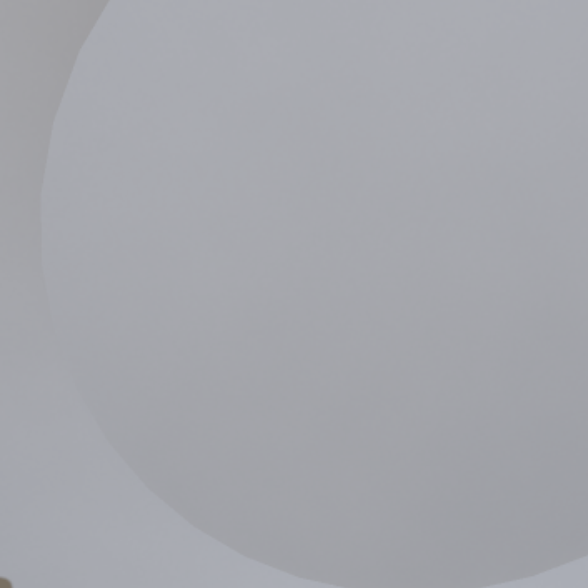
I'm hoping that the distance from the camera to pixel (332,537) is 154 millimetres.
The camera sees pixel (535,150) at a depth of 120 millimetres.
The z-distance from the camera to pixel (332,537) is 138 millimetres.
